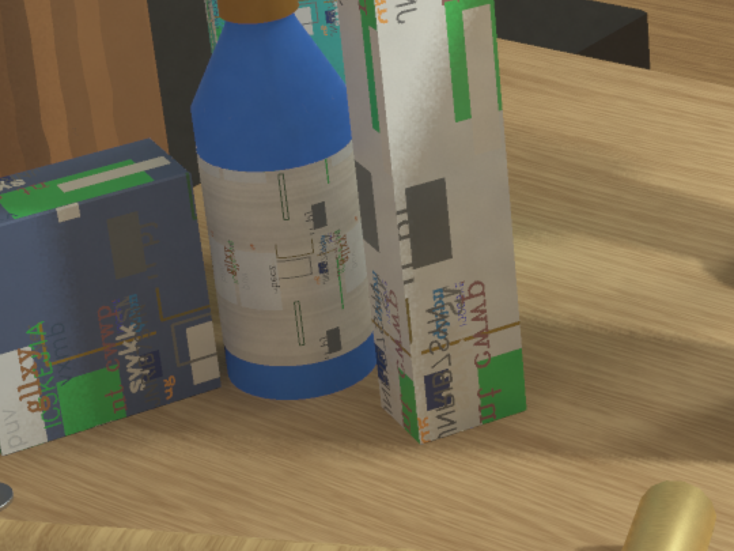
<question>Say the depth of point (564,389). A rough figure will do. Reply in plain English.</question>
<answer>I'd say 95 cm.</answer>
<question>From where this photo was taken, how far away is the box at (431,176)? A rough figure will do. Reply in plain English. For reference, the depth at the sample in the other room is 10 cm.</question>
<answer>That's 88 cm.</answer>
